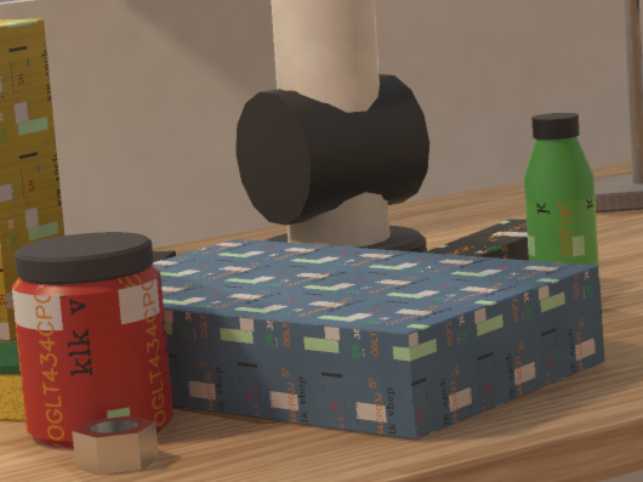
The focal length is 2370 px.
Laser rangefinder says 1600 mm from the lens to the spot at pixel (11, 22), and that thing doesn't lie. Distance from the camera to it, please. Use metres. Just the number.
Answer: 1.6
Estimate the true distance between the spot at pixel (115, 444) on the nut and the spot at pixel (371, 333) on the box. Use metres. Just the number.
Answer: 0.15
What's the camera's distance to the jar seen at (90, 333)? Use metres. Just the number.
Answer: 1.3
